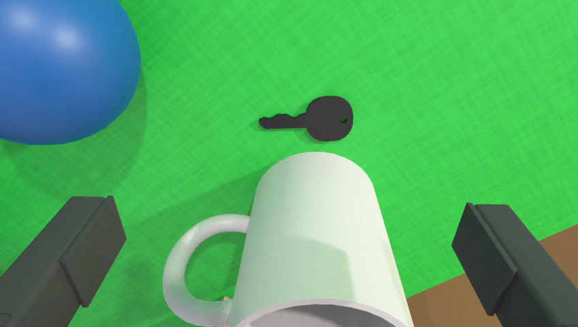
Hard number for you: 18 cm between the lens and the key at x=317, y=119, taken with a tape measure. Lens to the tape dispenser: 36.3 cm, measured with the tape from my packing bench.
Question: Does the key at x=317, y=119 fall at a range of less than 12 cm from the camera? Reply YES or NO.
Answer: NO

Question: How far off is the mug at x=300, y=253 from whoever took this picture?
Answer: ~13 cm

